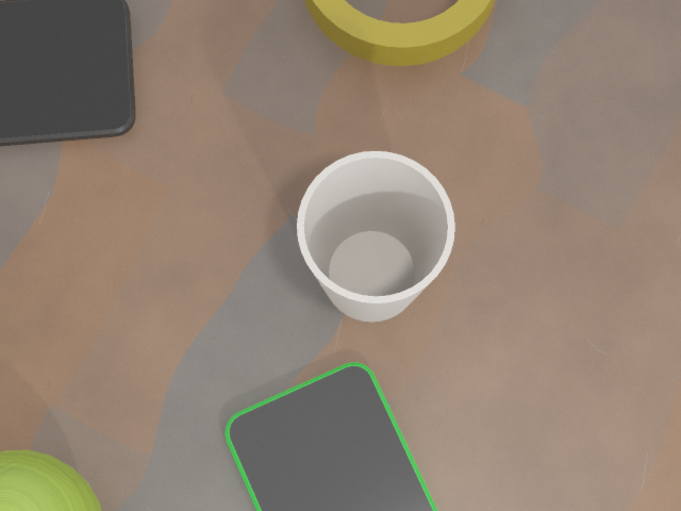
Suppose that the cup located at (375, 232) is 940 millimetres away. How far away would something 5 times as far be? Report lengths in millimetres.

4700 millimetres

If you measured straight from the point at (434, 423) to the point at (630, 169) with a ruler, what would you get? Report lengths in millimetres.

212 millimetres

